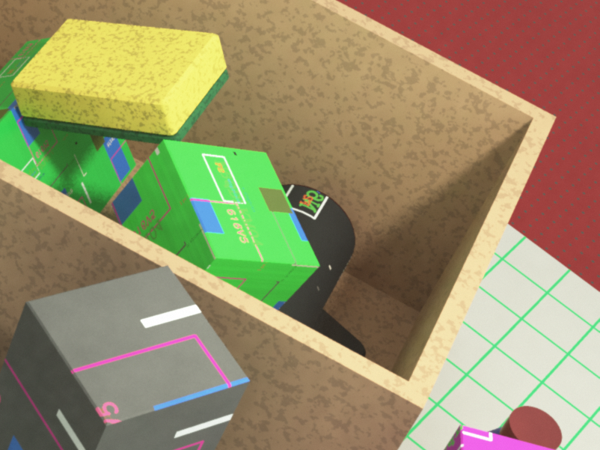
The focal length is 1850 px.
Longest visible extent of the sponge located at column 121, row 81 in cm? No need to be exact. 11
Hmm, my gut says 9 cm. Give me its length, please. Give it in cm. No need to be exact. 11
